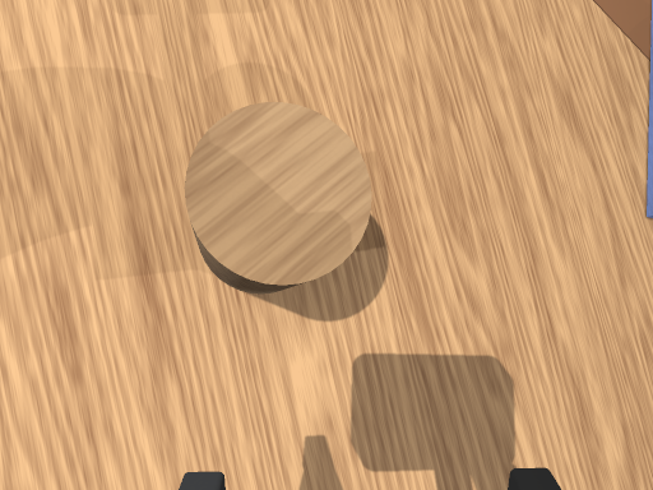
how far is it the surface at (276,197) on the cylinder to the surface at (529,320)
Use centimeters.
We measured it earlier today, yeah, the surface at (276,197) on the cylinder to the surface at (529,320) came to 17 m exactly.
Roughly 16.8cm. The 17 m figure must have the wrong number or unit.
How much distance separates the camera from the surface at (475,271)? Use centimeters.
roughly 24.5cm
